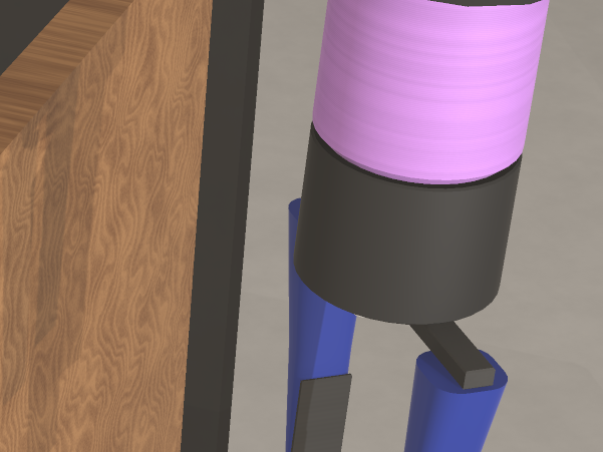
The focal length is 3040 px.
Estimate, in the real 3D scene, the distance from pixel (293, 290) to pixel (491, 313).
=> About 208.3 centimeters.
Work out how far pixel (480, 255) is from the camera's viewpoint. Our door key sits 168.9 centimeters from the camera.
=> It's roughly 85.1 centimeters from the lens.
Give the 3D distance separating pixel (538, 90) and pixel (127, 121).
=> About 239.2 centimeters apart.
